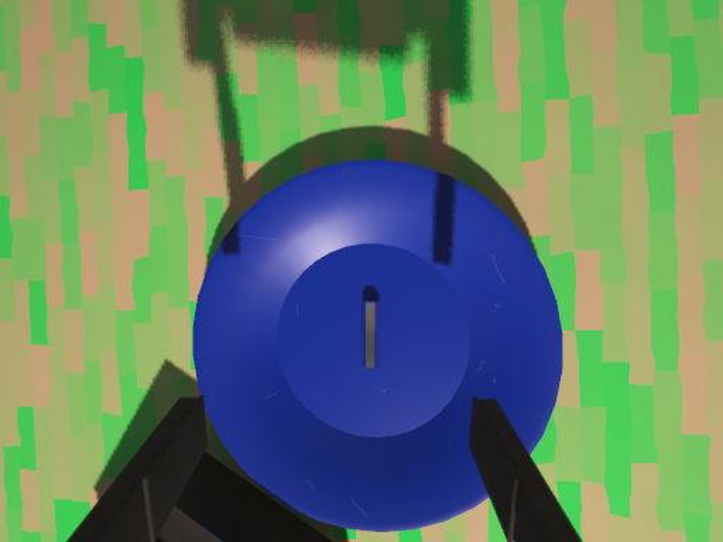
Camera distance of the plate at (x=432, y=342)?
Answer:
Around 0.19 m.
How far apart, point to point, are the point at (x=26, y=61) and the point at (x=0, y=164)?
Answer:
Around 0.057 m.
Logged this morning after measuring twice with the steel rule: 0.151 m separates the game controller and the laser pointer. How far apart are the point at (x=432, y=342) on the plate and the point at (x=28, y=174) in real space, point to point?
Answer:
Around 0.229 m.
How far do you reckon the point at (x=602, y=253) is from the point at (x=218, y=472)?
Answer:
Around 0.204 m.
